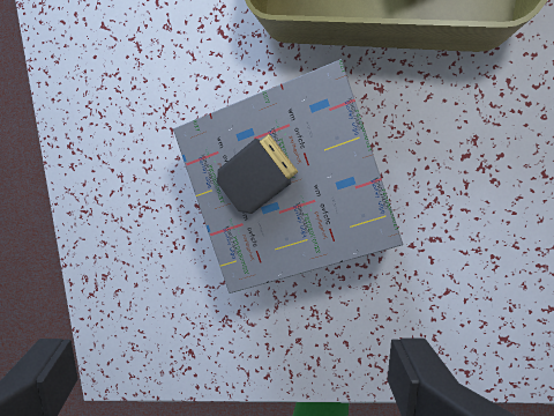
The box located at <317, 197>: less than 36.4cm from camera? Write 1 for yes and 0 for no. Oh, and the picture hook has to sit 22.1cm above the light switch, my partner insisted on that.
1.
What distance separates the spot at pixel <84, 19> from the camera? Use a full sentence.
The camera is separated from the spot at pixel <84, 19> by 40.8cm.
